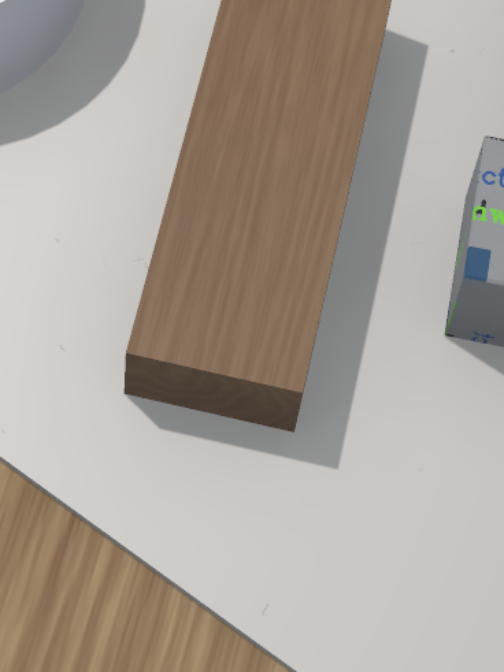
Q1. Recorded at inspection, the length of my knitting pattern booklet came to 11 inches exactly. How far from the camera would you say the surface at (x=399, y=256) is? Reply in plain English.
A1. Close to 26.4 inches.

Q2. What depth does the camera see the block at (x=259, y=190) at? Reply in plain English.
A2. I'd say 25.4 inches.

